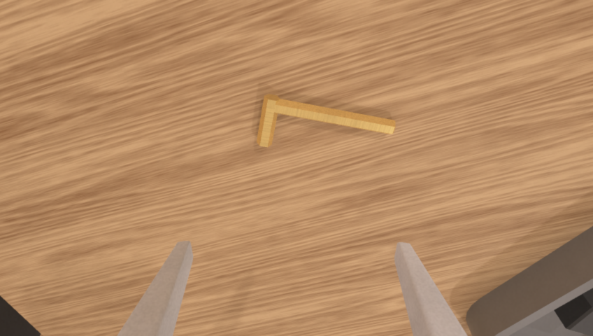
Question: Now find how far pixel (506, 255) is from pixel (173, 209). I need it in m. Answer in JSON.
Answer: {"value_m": 0.229}

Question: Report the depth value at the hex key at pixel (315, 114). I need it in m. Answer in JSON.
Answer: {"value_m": 0.211}

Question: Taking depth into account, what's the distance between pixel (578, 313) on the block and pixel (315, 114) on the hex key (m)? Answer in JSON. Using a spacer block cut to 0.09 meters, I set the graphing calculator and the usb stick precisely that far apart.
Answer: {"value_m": 0.233}

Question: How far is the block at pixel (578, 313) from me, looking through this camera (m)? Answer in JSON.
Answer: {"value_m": 0.274}

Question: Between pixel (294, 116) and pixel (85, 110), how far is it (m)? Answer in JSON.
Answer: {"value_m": 0.114}

